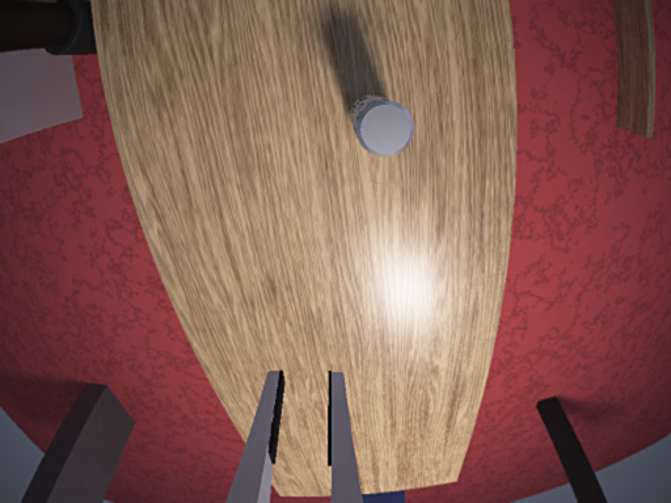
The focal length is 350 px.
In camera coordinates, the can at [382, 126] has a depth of 0.291 m.
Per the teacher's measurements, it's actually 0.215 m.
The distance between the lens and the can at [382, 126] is 0.215 m.
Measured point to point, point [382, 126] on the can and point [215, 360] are 0.388 m apart.
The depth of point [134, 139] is 0.308 m.
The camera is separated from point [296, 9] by 0.256 m.
